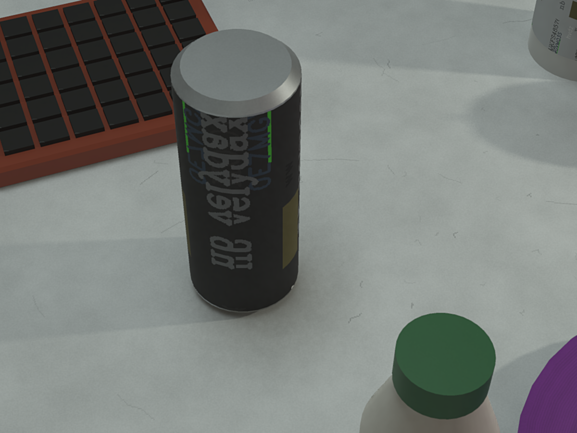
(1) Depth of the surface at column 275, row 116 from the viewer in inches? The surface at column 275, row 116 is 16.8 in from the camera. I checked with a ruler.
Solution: The surface at column 275, row 116 is at a depth of 16.8 in.
